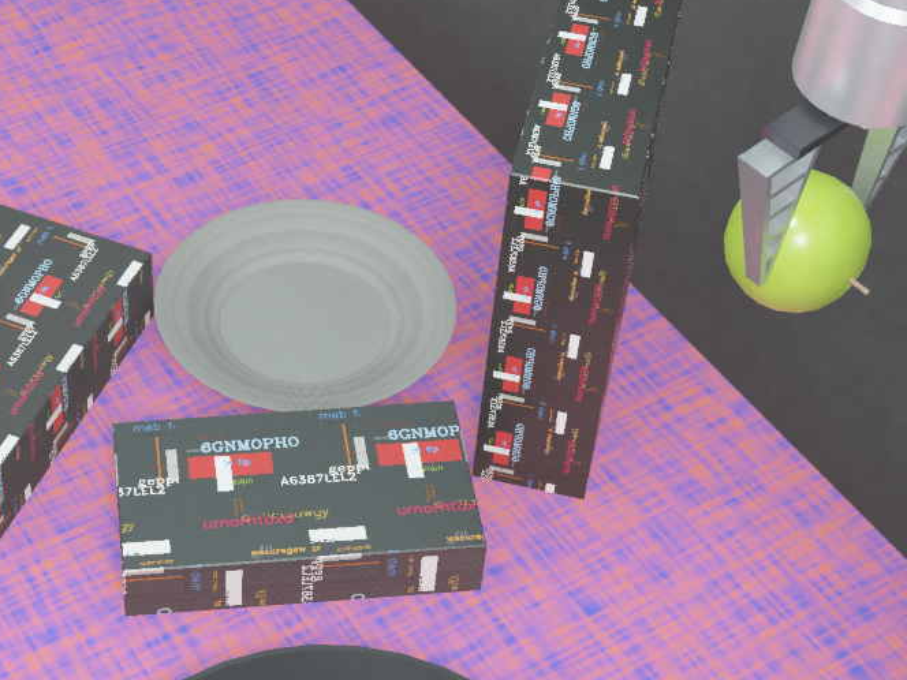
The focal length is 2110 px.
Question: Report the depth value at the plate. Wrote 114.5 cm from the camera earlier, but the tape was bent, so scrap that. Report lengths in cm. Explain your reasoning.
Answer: Physical size ≈ 16.6 cm
Edges: (155, 305), (455, 305)
Size in the image = 455 − 155 = 300 px
Distance from the camera = focal length × physical size / size in the image = 2110 × 16.6 / 300 = 116.8 cm
